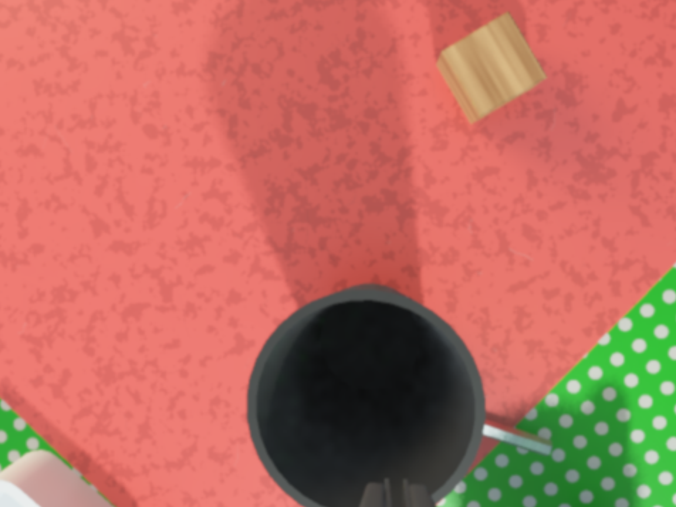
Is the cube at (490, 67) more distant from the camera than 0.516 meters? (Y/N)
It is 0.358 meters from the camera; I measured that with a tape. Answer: N
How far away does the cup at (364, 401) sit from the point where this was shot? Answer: Approx. 0.39 meters
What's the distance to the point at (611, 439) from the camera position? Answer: Approx. 0.407 meters
